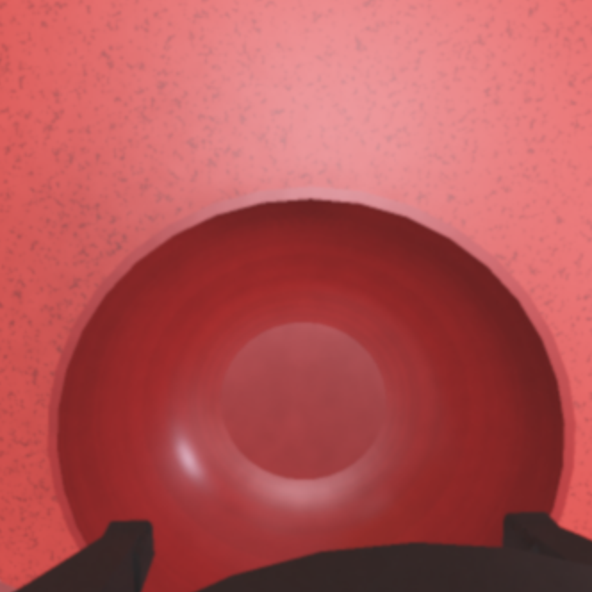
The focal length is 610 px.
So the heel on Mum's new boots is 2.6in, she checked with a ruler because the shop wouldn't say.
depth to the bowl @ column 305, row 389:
9in.
